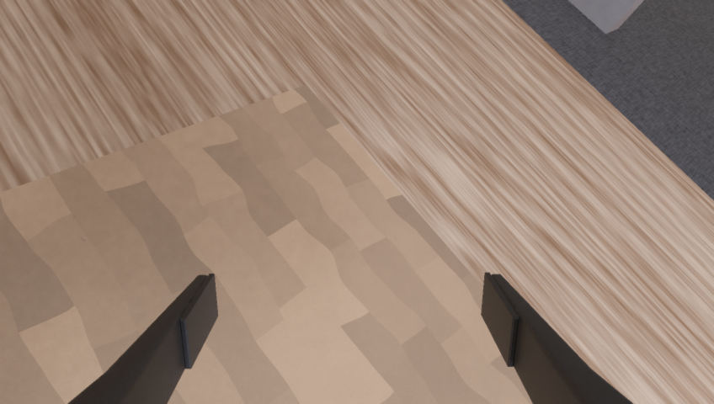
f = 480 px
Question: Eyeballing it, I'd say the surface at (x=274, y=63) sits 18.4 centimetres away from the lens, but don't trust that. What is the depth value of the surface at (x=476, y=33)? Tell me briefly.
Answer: About 43.1 centimetres from the camera.

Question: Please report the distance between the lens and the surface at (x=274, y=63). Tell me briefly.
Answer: I'd say 32.6 centimetres.

